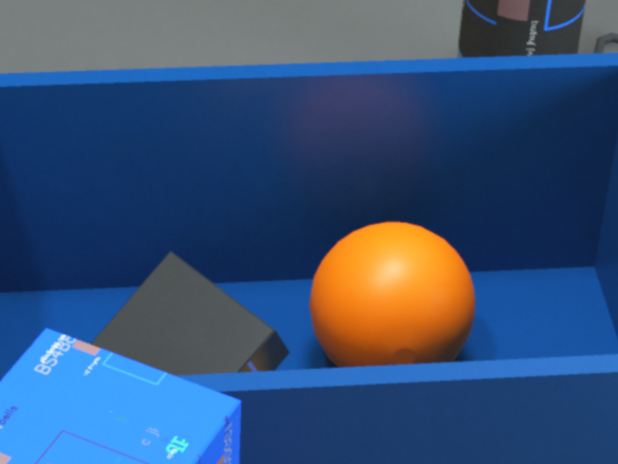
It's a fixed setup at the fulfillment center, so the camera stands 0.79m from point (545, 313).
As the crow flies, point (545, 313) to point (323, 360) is 0.09m.
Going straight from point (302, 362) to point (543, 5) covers 0.17m.
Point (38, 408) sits 0.53m from the camera.
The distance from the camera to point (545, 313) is 0.79m.
